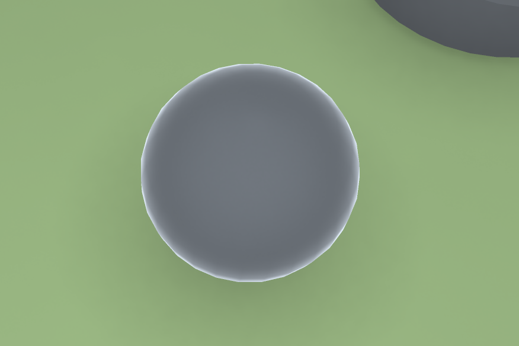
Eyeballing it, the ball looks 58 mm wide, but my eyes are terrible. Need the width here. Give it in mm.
63 mm
